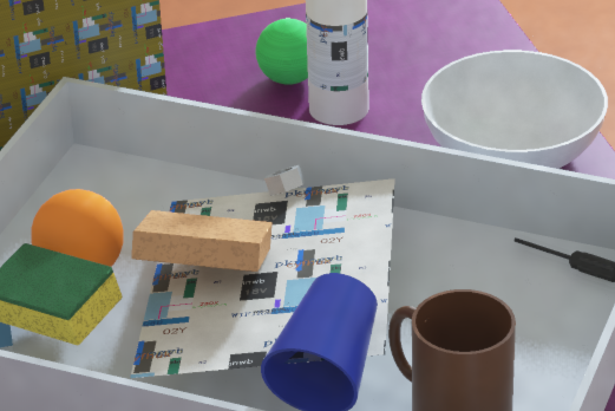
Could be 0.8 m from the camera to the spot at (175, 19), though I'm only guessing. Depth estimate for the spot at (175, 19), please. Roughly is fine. 3.8 m
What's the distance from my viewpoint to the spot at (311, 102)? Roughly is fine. 2.2 m
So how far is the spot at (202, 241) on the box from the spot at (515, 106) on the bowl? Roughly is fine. 0.5 m
